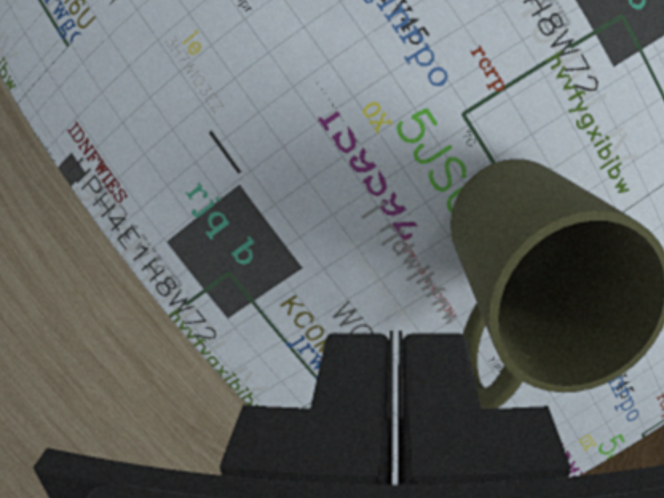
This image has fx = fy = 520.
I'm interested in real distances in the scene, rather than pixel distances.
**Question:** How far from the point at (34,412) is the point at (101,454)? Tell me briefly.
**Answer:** Roughly 21.8 centimetres in a straight line.

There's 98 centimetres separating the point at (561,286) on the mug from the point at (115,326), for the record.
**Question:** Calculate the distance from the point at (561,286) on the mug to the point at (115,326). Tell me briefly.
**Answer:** Straight line: 98 centimetres.

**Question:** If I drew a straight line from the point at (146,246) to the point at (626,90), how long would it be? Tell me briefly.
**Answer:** 25.8 centimetres

